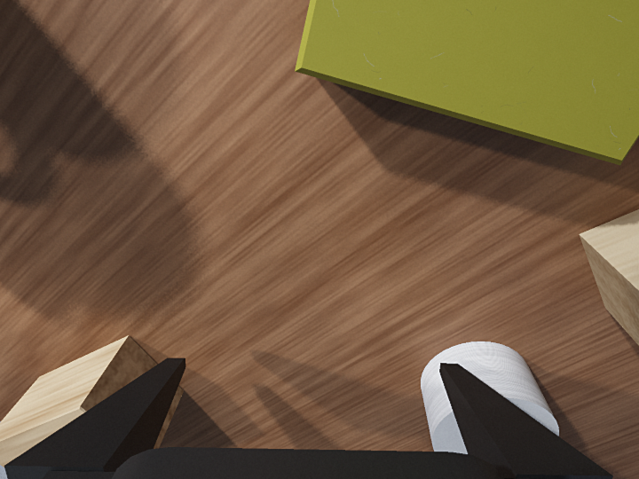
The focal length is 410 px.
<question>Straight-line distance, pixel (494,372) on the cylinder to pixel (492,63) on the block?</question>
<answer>I'd say 11.4 cm.</answer>
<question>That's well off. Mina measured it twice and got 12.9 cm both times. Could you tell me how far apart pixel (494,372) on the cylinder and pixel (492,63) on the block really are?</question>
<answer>Straight line: 12.9 cm.</answer>
